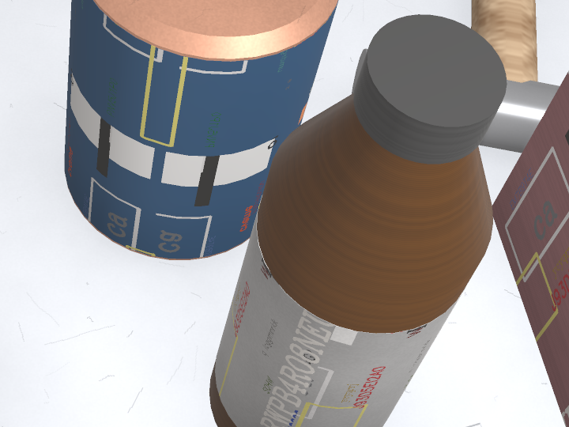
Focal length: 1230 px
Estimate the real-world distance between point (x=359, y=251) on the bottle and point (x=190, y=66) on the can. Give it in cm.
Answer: 7.8
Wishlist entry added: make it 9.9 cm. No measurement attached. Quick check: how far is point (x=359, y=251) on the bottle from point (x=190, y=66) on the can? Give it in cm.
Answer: 7.8
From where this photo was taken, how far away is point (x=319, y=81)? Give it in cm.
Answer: 46
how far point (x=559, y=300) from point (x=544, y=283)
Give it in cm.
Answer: 1.1
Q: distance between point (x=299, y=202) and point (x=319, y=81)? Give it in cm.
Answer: 18.6
